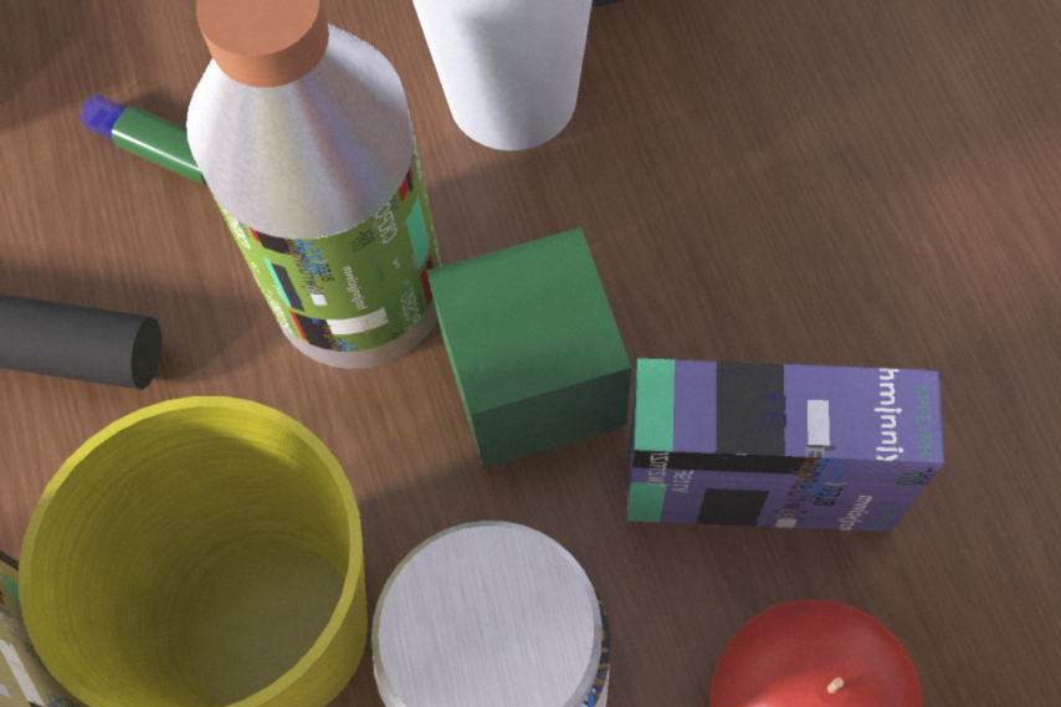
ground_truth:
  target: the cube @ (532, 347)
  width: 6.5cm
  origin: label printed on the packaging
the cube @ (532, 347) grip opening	6.5cm
